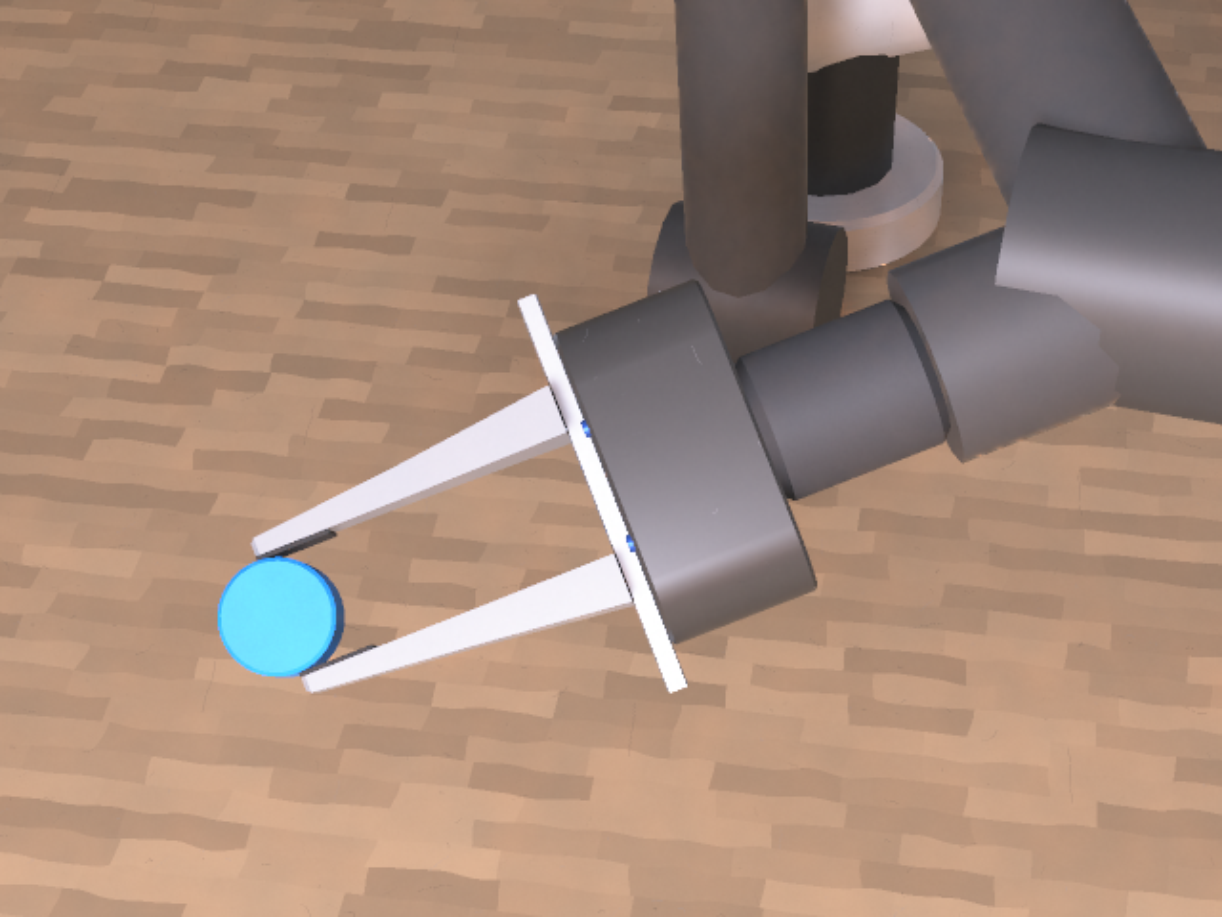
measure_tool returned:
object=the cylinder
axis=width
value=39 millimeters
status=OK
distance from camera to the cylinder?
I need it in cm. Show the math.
Actual size = 3.9 cm (from the question)
Opposite edges: (218, 618), (344, 618)
Size in the image = 344 - 218 = 126 px
Focal length ≈ 2810 px
Distance = focal length * actual size / size in the image = 2810 * 3.9 / 126 = 87.0 cm
